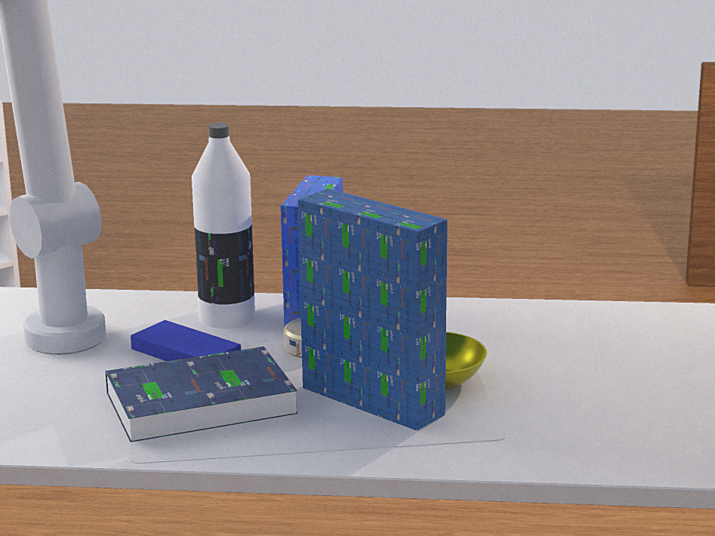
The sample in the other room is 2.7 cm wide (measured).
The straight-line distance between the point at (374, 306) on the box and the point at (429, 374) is 12 cm.
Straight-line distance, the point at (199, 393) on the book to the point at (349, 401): 20 cm.
